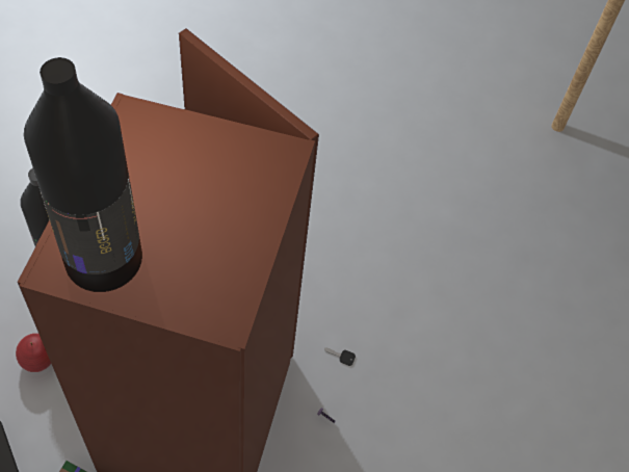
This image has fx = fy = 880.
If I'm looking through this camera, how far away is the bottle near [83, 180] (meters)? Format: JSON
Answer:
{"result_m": 0.799}
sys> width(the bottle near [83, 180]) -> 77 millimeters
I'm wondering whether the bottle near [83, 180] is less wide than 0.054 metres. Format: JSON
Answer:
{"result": false}
